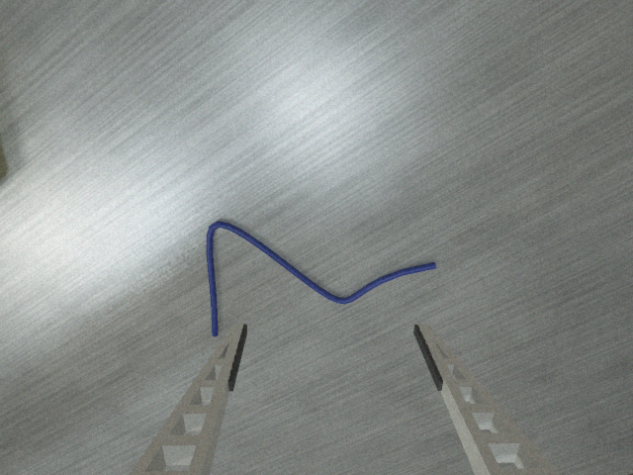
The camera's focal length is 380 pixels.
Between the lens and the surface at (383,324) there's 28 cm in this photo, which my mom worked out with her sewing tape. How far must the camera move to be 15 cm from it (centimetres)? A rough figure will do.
13 cm.
